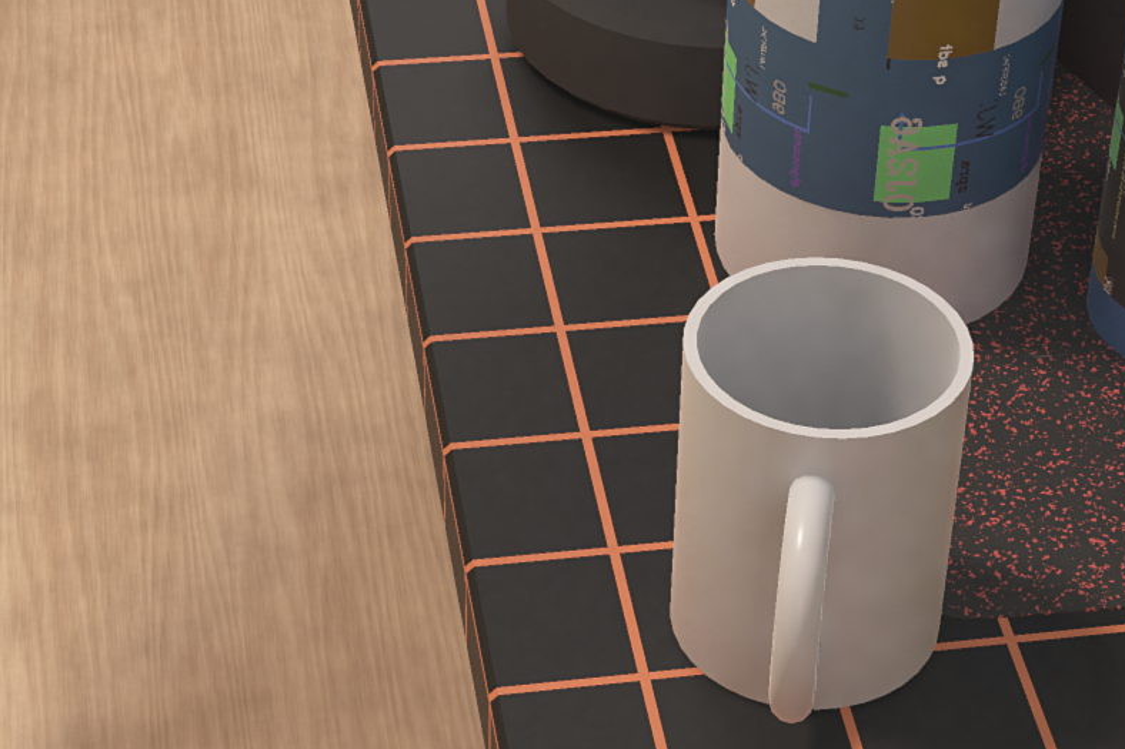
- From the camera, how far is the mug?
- about 65.8 cm
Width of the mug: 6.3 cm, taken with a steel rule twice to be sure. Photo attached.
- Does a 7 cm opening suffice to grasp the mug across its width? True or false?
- true
